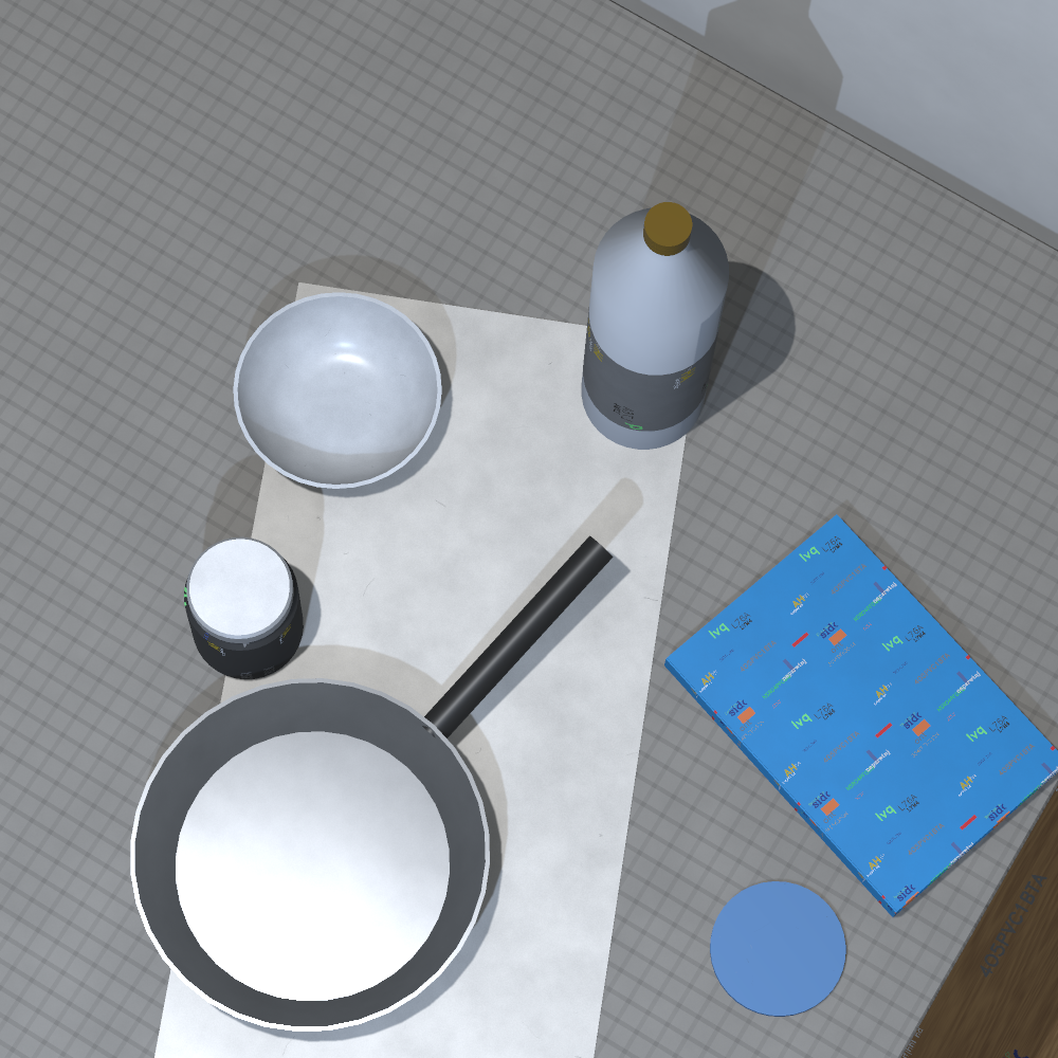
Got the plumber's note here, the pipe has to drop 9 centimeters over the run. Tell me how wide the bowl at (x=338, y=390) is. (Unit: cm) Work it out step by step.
Distance ~ 241.6 cm
Opposite edges: (266, 319), (408, 460)
Size in the image = sqrt((408 - 266)**2 + (460 - 319)**2) = 200 px
Focal length ~ 3460 px
Real size = distance * size in the image / focal length = 241.6 * 200 / 3460 = 14.0 cm
